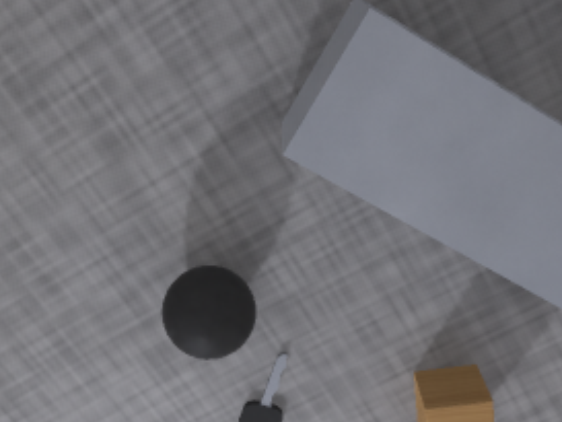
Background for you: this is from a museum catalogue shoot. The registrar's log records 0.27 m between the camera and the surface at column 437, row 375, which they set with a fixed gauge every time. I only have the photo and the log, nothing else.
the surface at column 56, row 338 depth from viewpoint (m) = 0.27
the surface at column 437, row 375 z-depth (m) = 0.27
